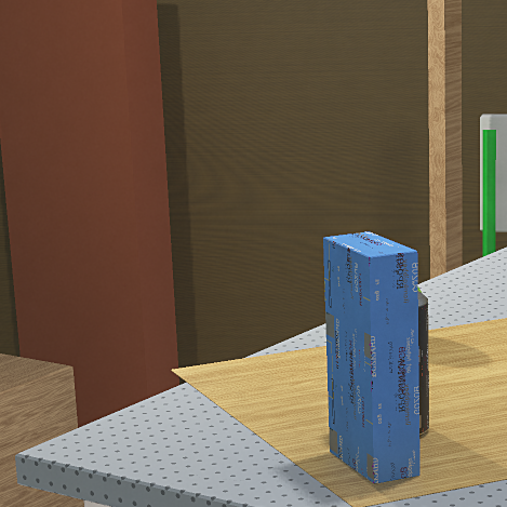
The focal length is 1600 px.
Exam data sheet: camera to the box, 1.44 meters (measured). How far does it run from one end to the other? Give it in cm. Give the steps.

Depth = 144.0 cm, as given
Opposite edges: (369, 232), (377, 482)
Span in the image = √((377 - 369)² + (482 - 232)²) = 250 px
Real span = depth × span in the image / focal length = 144.0 × 250 / 1600 = 22.5 cm
